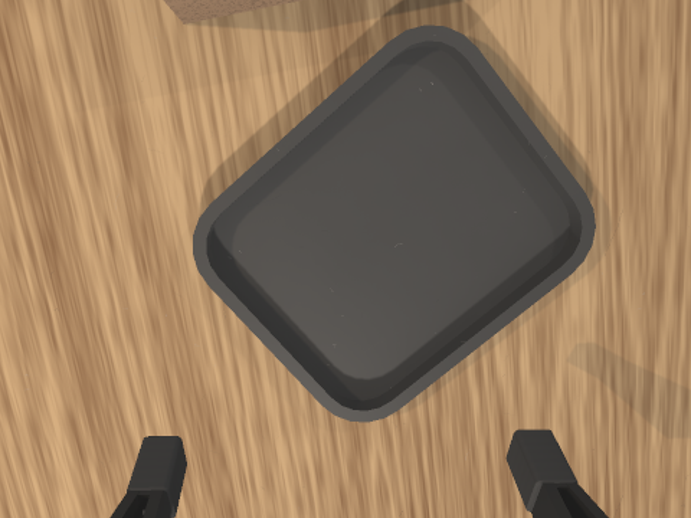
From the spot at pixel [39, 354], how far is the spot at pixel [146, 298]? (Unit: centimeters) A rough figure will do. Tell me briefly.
~8 centimeters

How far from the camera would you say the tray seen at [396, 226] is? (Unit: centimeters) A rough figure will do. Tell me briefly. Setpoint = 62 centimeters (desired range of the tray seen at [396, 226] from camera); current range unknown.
That's 31 centimeters.

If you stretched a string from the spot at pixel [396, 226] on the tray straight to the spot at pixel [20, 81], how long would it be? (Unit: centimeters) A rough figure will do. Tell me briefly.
I'd say 23 centimeters.

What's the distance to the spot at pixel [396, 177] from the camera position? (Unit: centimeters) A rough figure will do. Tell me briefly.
31 centimeters from the camera.

